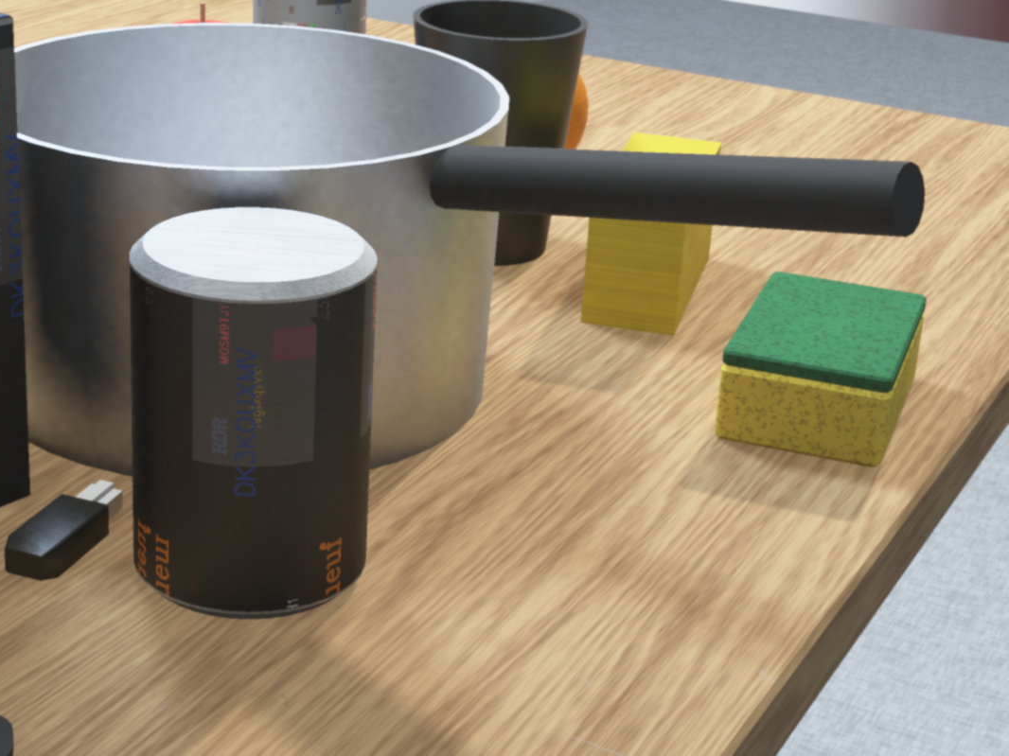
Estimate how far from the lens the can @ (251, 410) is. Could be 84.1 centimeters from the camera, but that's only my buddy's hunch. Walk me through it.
Real size: about 12.6 cm
Opposite edges: (253, 208), (253, 619)
Apparent size = 619 - 208 = 411 px
Focal length: about 2020 px
Distance = focal length * real size / apparent size = 2020 * 12.6 / 411 = 61.9 cm
